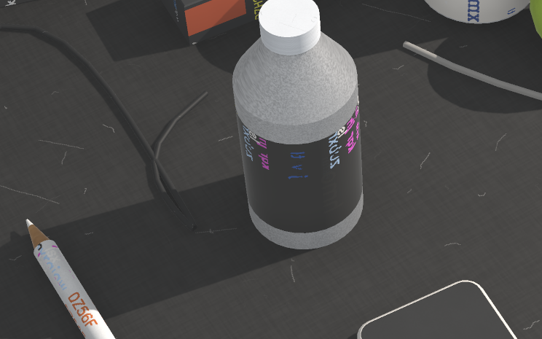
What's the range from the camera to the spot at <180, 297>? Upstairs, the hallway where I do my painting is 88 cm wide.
91 cm
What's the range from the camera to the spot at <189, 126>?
98.5 cm
